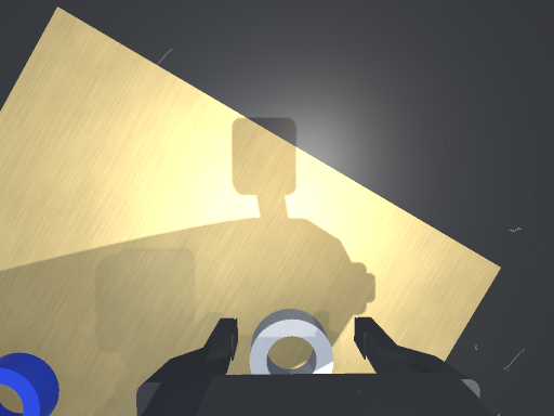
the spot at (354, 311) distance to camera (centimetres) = 22.7
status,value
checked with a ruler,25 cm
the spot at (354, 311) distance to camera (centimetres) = 25
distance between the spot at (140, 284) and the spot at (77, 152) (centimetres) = 10.7
